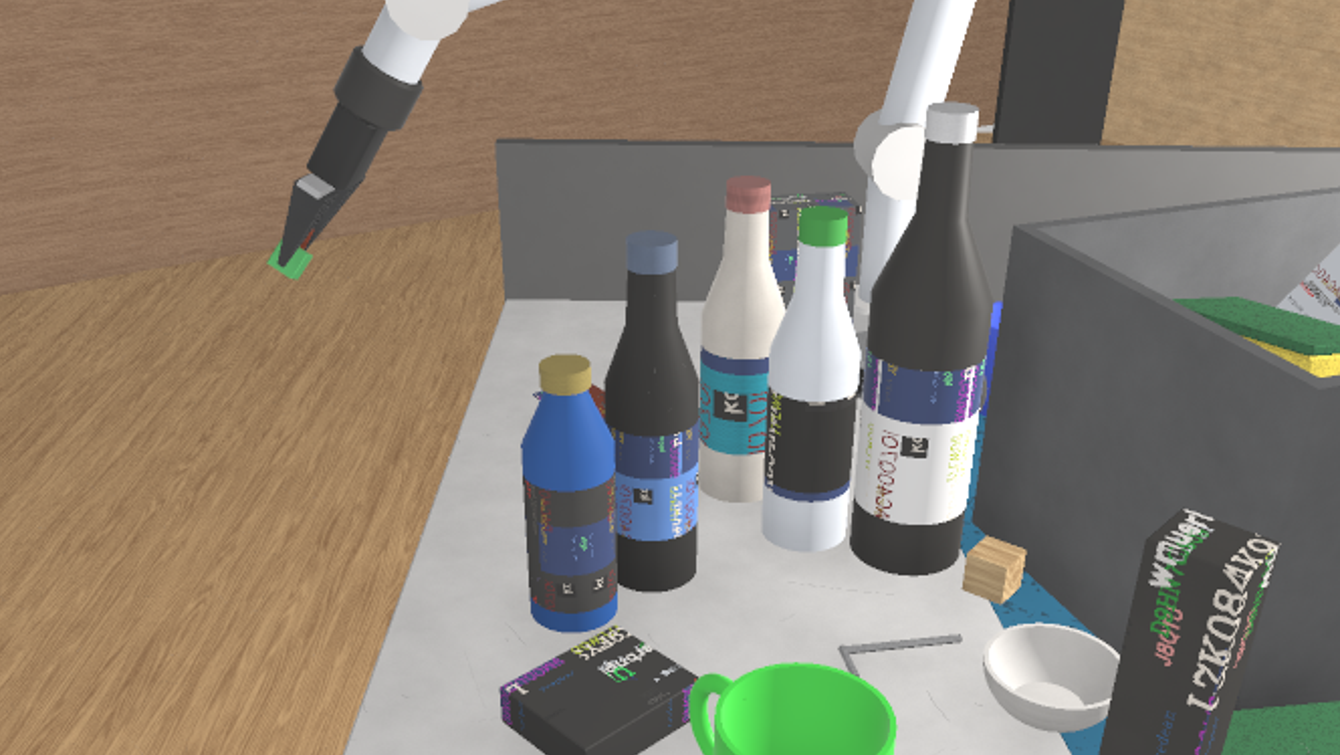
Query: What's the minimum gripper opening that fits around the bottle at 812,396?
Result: 0.056 meters
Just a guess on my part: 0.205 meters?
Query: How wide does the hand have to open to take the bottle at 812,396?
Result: 0.056 meters
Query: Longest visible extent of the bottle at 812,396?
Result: 0.234 meters
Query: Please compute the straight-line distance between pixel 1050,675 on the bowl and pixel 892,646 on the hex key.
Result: 0.094 meters
